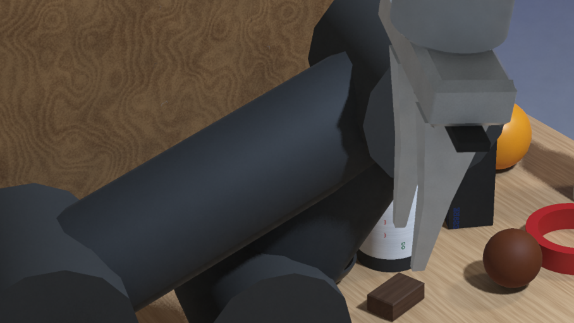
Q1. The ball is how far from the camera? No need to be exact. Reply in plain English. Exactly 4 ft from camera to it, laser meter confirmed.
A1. The camera is separated from the ball by 4 ft.

